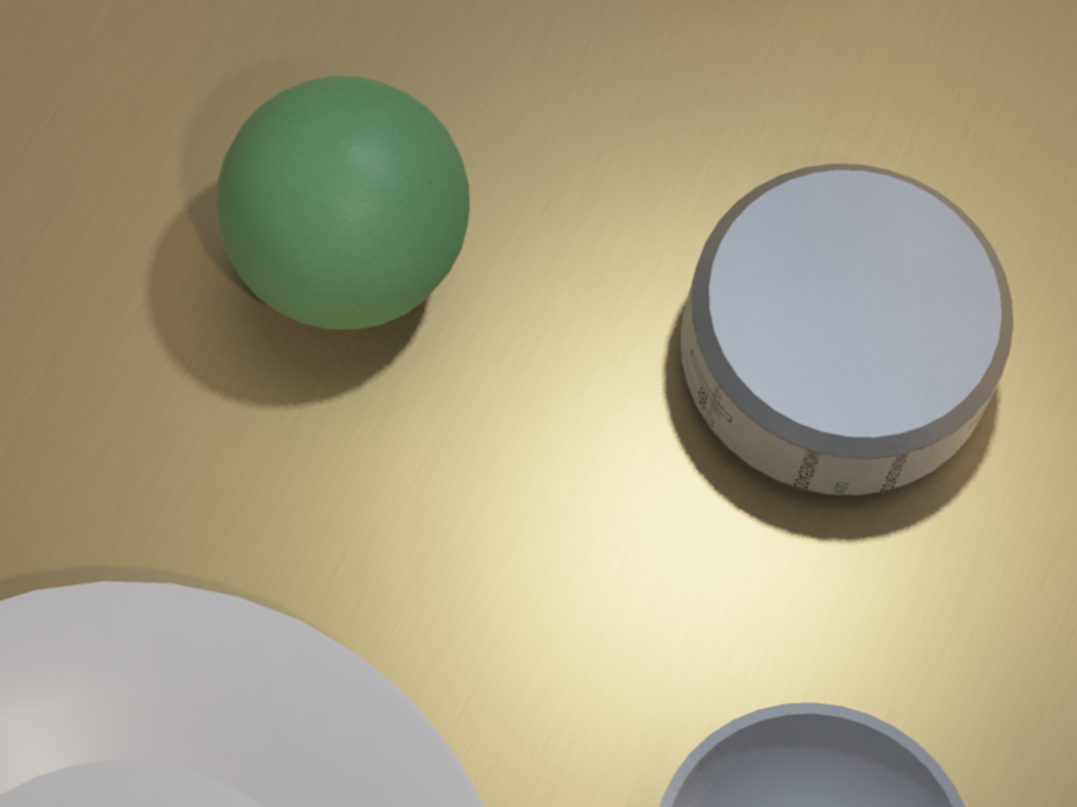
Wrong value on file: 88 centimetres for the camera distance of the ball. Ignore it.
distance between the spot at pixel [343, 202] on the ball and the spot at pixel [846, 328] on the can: 14 centimetres.
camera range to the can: 89 centimetres.
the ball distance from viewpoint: 86 centimetres.
